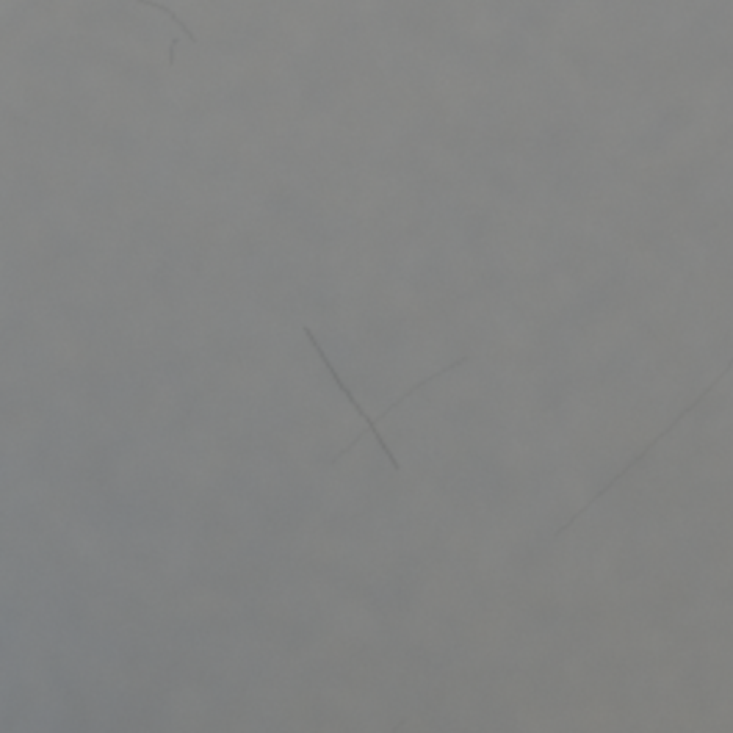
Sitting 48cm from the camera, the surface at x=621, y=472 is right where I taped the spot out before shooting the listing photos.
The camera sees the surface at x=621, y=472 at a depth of 48cm.
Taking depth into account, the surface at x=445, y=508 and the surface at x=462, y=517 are 0.2cm apart.
